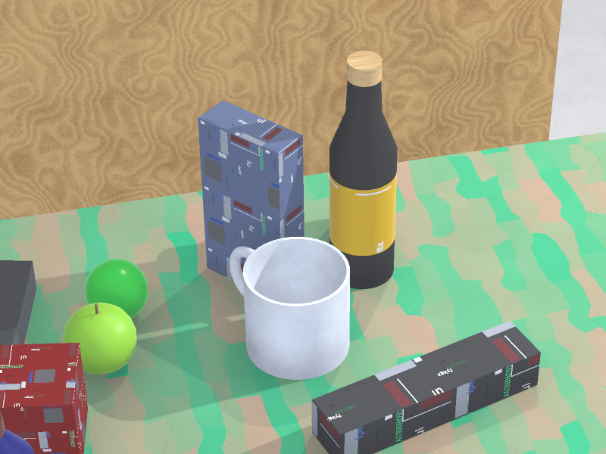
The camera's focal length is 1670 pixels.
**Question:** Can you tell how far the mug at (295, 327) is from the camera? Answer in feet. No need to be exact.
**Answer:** 5 ft

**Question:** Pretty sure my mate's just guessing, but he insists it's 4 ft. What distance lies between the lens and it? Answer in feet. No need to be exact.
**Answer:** 5 ft

